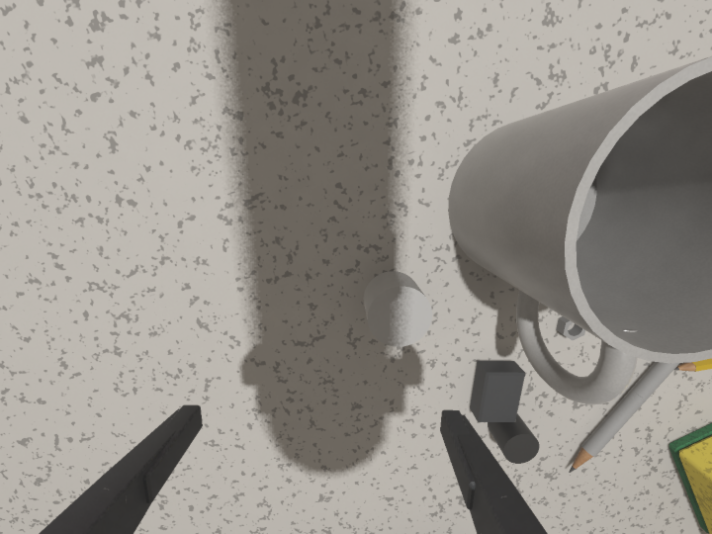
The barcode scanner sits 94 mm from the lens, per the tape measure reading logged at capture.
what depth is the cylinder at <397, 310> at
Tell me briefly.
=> 156 mm or so.
